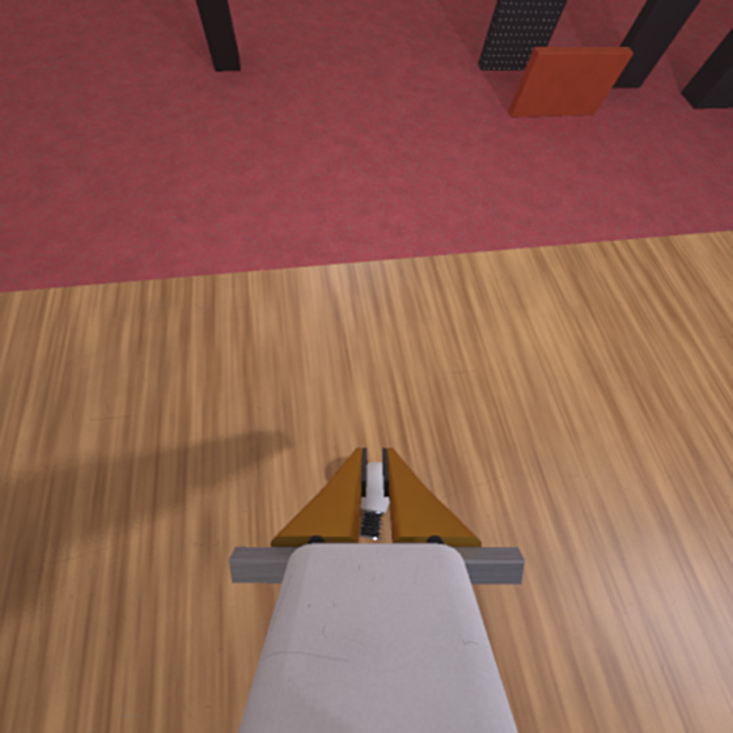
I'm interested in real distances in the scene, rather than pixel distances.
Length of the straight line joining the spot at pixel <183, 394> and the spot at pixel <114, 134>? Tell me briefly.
Somewhere around 1564mm.
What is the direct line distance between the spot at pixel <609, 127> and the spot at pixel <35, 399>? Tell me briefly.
About 2081mm, straight-line.
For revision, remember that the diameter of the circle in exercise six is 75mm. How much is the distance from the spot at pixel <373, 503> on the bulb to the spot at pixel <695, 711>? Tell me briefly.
About 193mm, straight-line.
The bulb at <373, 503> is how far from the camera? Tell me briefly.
Somewhere near 187mm.
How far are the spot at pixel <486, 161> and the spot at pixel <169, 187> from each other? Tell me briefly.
roughly 1159mm
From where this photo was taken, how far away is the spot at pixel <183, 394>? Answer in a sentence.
I'd estimate 223mm.
